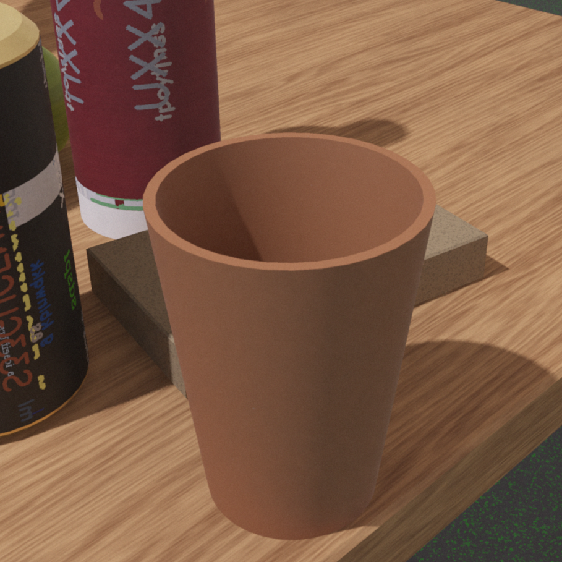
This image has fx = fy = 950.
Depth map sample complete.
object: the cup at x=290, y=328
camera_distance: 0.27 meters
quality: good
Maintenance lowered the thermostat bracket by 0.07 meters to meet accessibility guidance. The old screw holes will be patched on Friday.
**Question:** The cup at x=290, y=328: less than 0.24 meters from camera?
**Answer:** Nope.

